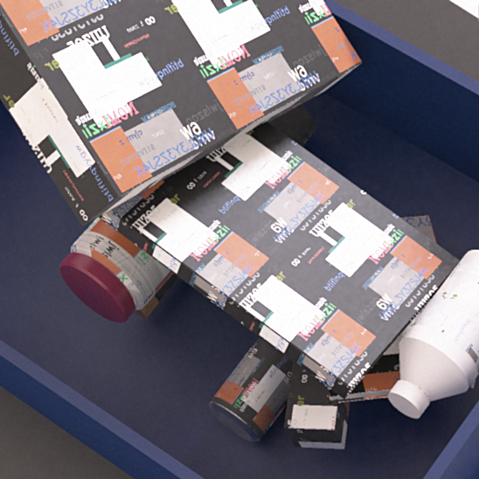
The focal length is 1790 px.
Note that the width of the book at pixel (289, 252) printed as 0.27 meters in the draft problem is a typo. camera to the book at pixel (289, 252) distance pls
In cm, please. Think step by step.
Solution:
True span ≈ 21.4 cm
Endpoints: (184, 168), (403, 331)
Span in the image = √((403 − 184)² + (331 − 168)²) = 273 px
Depth = focal length × true span ÷ span in the image = 1790 × 21.4 ÷ 273 = 140.3 cm
